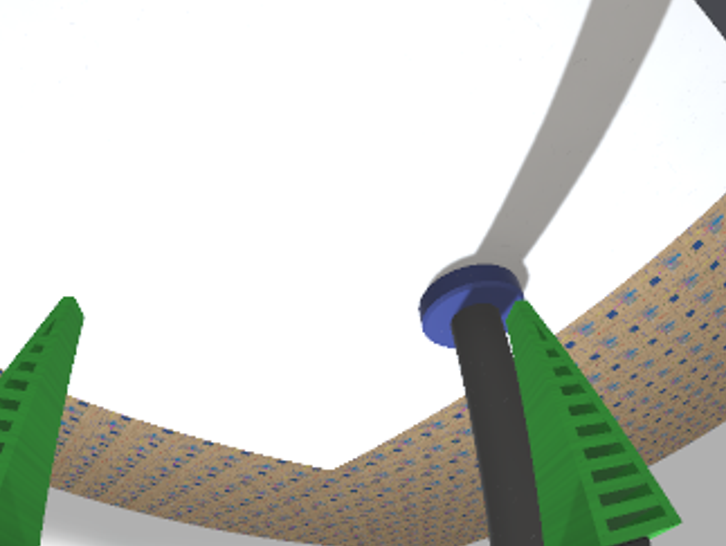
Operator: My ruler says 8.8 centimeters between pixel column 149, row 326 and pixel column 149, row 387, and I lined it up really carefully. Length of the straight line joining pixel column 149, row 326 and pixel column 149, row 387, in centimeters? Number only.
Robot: 8.8
